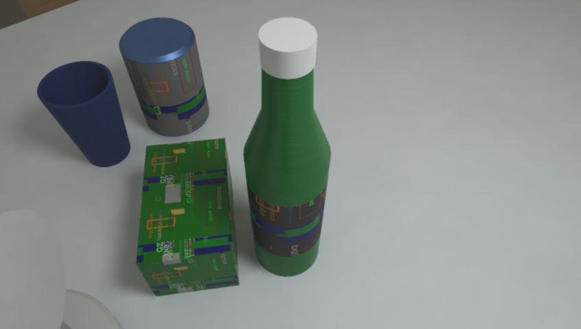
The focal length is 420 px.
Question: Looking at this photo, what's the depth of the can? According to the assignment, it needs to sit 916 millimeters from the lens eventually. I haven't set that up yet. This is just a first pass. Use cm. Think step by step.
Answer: Physical span: about 12.5 cm
Edge pixels: (148, 19), (190, 133)
Apparent span = sqrt((190 - 148)^2 + (133 - 19)^2) = 121 px
Depth = focal length * physical span / apparent span = 420 * 12.5 / 121 = 43.4 cm
